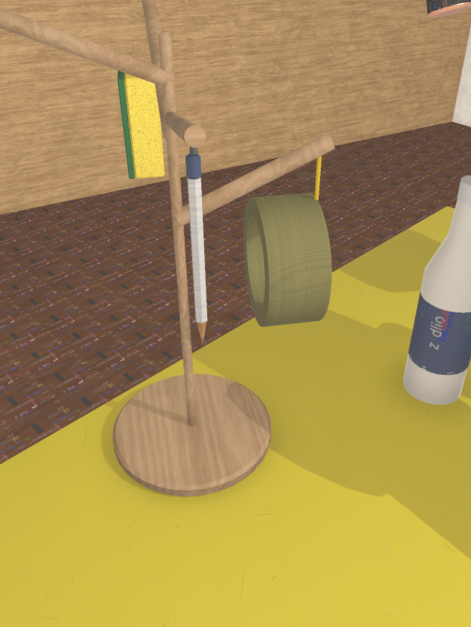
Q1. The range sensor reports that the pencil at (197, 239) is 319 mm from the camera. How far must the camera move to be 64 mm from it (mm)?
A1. Going by the figure you gave, it's 255 mm.

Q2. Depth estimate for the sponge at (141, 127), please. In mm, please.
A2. The depth is 639 mm.

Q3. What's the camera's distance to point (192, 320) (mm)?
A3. It's 2503 mm away.

